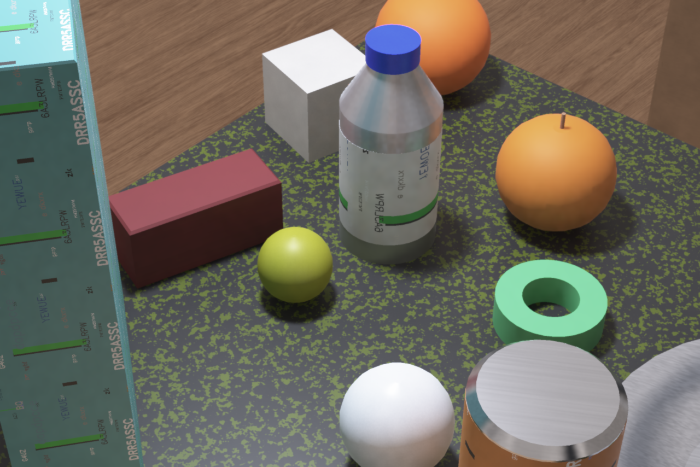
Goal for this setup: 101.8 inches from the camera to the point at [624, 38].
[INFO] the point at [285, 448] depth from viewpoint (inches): 26
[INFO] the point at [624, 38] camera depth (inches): 104.4
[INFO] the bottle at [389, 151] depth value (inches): 28.1
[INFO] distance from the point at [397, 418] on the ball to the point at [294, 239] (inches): 5.8
